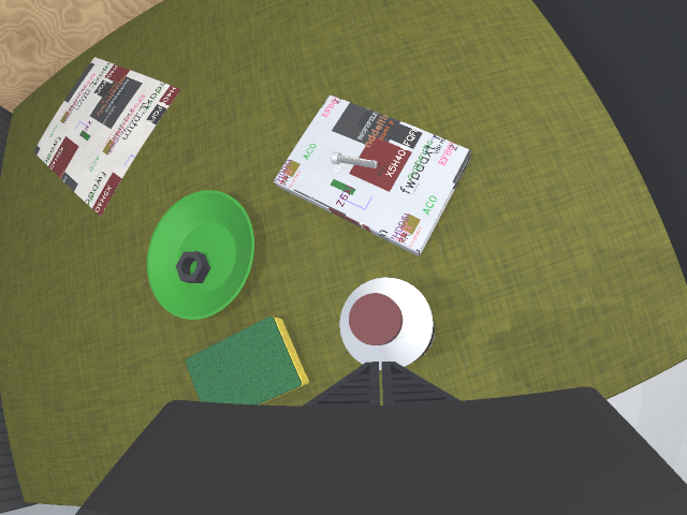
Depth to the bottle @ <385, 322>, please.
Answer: 22.5 cm
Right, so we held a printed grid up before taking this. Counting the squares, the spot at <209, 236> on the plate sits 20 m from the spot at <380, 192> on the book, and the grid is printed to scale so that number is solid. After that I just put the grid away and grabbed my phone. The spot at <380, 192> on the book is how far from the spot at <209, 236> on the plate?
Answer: I think there's been a mix-up: it looks like 19.7 cm, not 20 m.
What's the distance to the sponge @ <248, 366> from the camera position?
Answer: 36.9 cm
